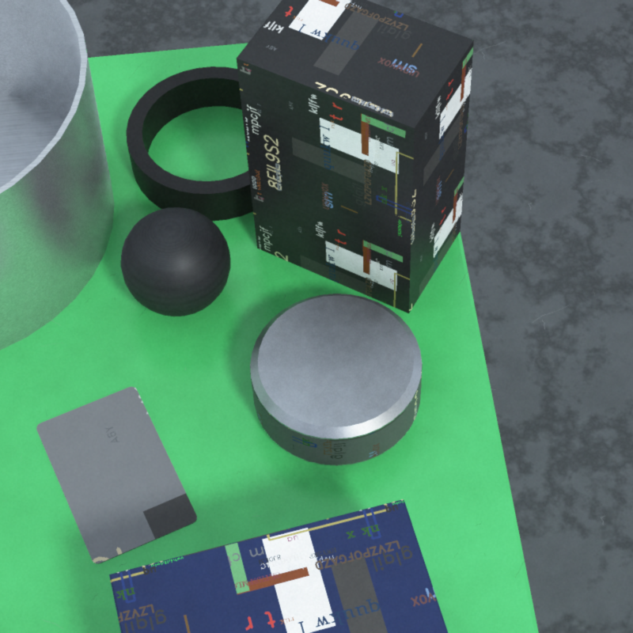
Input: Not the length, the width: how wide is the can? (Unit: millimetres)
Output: 83 millimetres
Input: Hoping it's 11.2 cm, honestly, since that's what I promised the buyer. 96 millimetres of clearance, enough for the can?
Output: yes
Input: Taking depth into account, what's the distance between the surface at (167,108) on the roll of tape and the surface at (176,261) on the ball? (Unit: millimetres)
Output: 145 millimetres
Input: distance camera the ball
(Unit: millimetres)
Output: 768 millimetres
